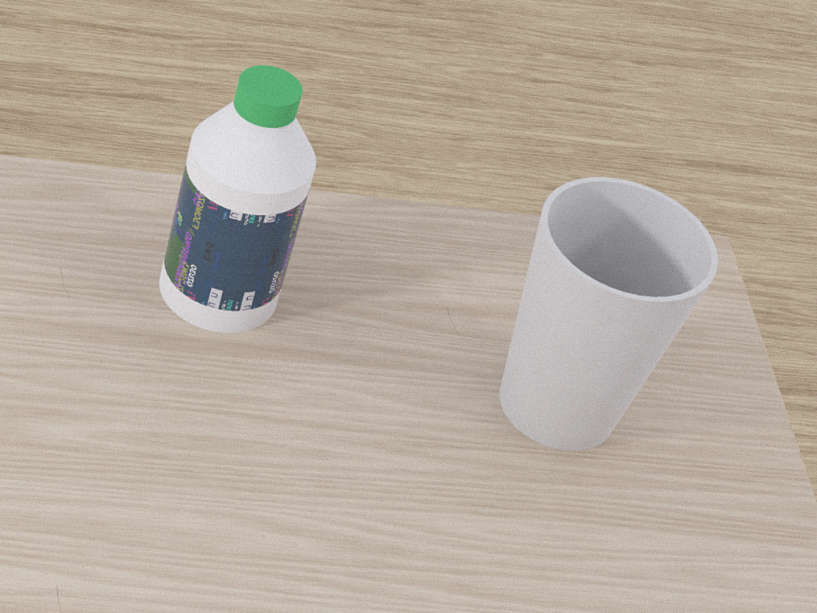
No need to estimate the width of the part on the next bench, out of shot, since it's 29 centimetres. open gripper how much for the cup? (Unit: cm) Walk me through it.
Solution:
Depth ~ 95.2 cm
Endpoints: (528, 270), (660, 357)
Apparent span = sqrt((660 - 528)**2 + (357 - 270)**2) = 158 px
Focal length ~ 2060 px
Actual span = depth * apparent span / focal length = 95.2 * 158 / 2060 = 7.3 cm
